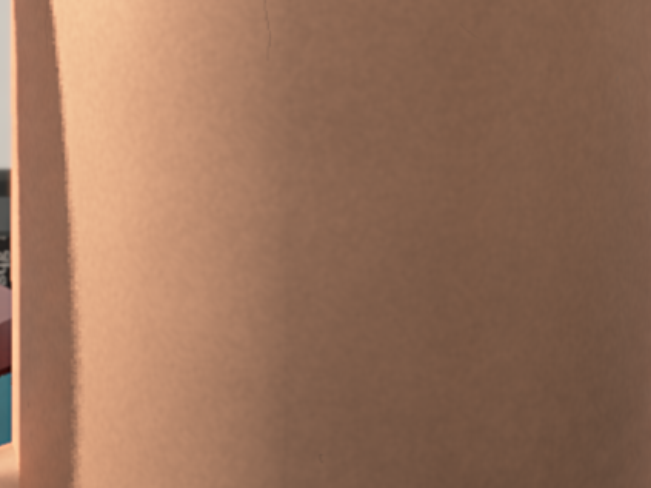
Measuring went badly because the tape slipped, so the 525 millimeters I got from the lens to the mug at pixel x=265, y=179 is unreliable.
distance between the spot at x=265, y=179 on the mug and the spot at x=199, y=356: 17 millimeters
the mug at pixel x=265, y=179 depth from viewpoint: 187 millimeters
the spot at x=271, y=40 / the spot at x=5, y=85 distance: 2840 millimeters
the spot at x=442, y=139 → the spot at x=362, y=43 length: 11 millimeters
